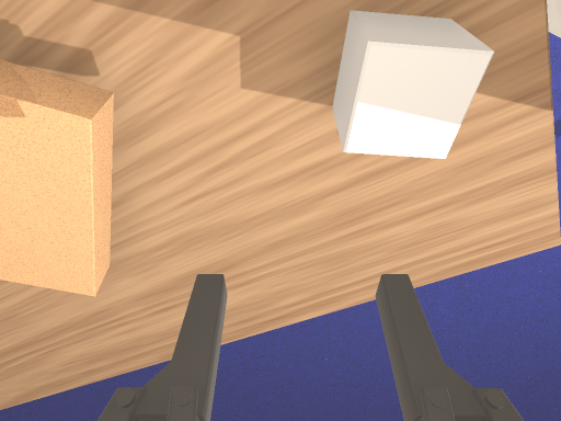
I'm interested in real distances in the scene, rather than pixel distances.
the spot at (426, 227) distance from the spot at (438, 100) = 15.8 centimetres
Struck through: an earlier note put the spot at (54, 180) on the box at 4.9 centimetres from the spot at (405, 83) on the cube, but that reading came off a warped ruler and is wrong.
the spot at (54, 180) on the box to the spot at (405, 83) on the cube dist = 21.3 centimetres
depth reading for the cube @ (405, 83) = 16.2 centimetres
